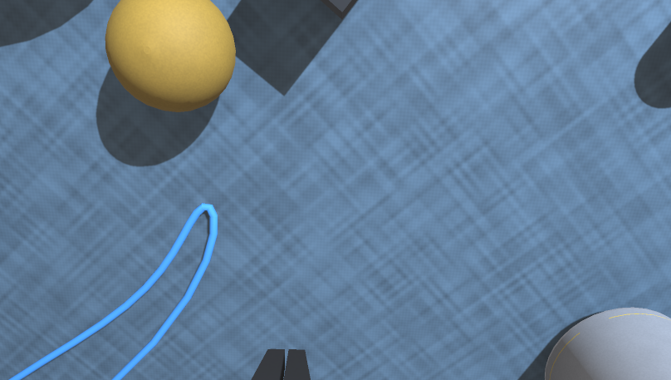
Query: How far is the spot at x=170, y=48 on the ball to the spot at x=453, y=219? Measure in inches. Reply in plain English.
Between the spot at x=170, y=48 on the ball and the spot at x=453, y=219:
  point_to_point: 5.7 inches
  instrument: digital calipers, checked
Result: The 3D distance between the spot at x=170, y=48 on the ball and the spot at x=453, y=219 comes to 5.7 inches.
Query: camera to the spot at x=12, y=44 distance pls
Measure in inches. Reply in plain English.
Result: Relative to the camera, the spot at x=12, y=44 sits at a depth of 7.3 inches.
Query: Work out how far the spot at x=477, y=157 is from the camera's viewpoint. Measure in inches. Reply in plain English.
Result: The distance from the camera to the spot at x=477, y=157 is 7.8 inches.
